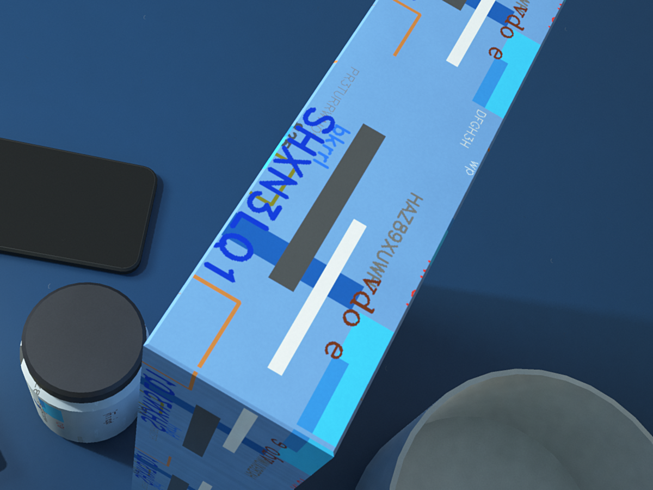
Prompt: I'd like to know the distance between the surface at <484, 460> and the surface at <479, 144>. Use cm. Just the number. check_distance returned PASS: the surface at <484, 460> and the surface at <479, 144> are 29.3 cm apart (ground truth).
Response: 29.3

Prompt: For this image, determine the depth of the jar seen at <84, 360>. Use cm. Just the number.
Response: 35.6

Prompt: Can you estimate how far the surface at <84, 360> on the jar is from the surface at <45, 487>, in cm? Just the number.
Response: 10

